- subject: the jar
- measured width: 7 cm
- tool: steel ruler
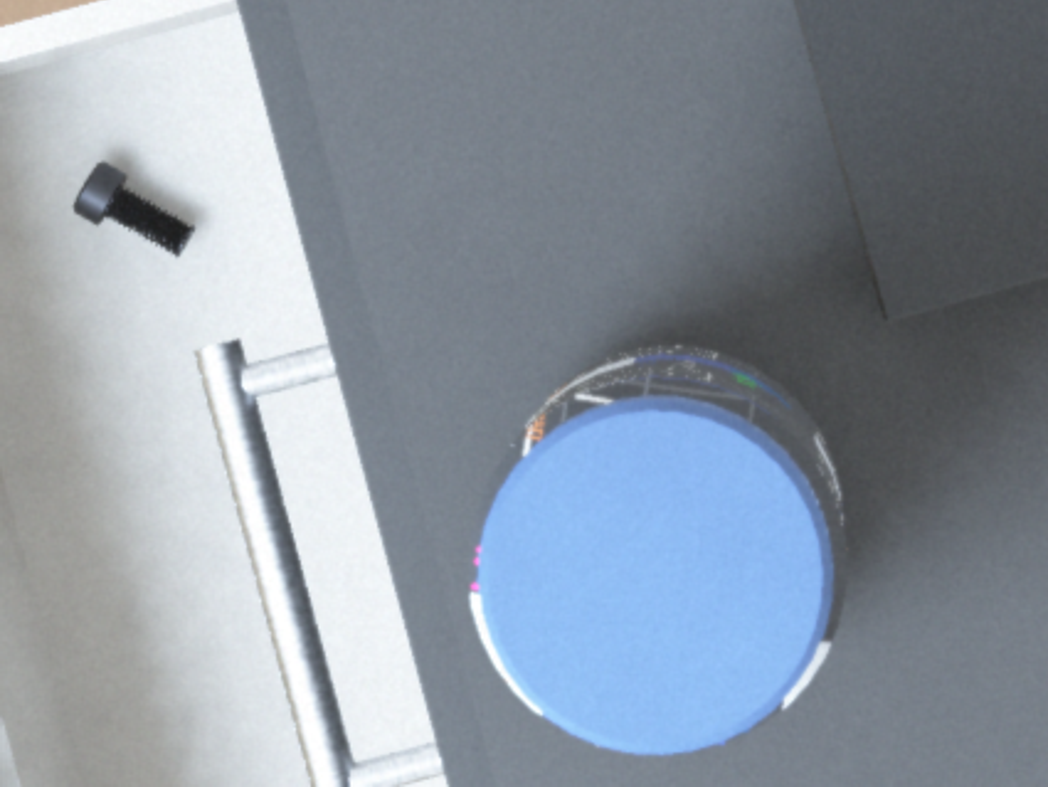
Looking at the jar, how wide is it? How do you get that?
Real size ~ 7.0 cm (given)
So the width is 7.0 cm.
